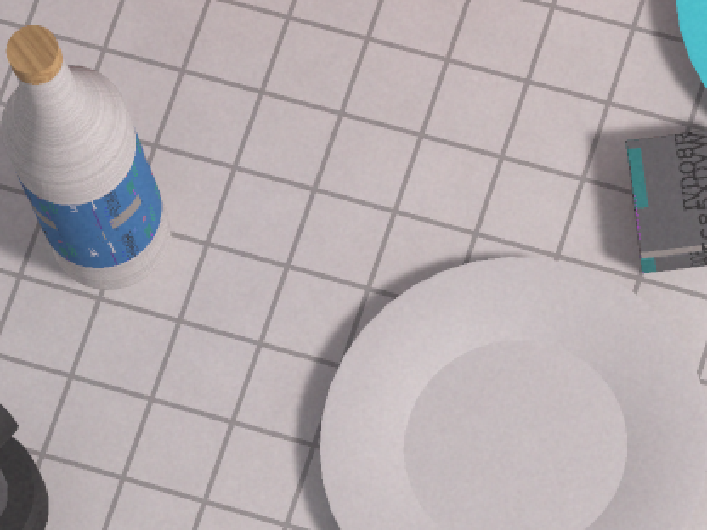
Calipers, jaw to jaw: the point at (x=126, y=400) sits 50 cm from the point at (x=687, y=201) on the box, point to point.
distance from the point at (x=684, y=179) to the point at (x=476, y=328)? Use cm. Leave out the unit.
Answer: 21
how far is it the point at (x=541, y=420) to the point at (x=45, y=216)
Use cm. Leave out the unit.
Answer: 45
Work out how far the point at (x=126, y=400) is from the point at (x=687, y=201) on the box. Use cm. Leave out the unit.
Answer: 50
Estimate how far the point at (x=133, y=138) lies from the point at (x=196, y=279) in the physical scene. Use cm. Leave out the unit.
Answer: 22
